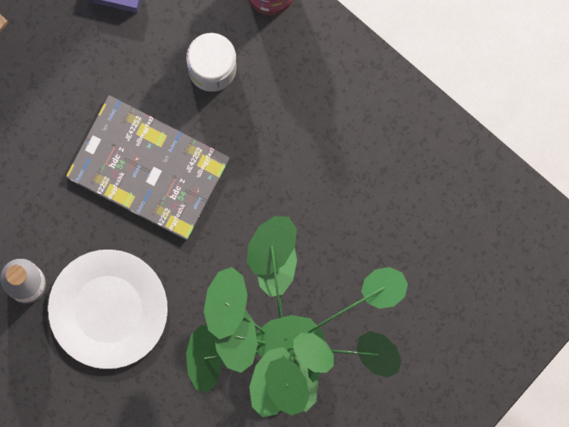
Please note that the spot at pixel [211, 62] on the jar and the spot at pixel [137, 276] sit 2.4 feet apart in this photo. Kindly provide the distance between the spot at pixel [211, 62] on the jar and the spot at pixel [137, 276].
2.4 feet
